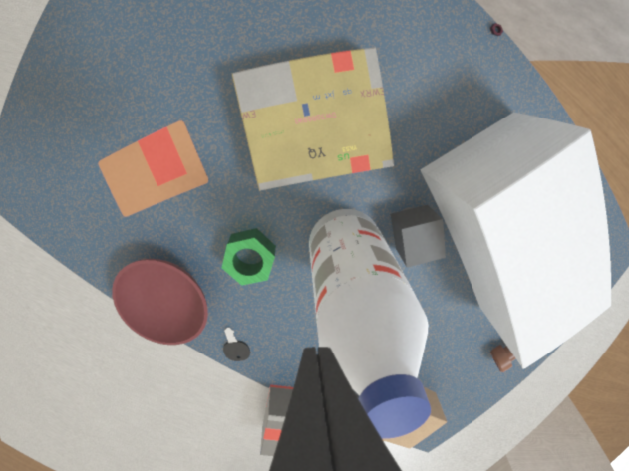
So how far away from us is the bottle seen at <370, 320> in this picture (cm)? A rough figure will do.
That's 16 cm.
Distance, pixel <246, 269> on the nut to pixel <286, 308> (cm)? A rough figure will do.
Roughly 6 cm.
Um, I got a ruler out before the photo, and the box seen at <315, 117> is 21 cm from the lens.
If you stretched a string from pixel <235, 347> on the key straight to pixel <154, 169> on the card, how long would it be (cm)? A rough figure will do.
Straight line: 18 cm.
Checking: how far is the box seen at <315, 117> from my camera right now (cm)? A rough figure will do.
21 cm.
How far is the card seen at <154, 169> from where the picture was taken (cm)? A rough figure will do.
The depth is 24 cm.
